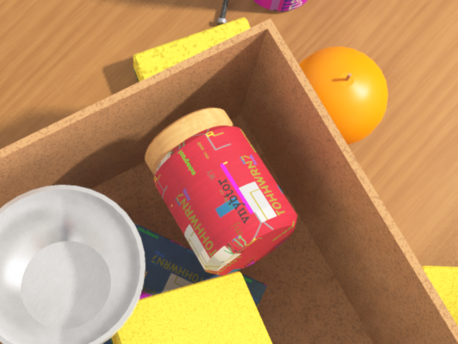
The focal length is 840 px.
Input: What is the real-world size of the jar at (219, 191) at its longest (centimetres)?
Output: ~10.8cm
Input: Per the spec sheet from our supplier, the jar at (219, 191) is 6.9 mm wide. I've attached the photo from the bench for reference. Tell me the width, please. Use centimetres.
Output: 6.9 mm can't be right. It looks like about 6.9cm.
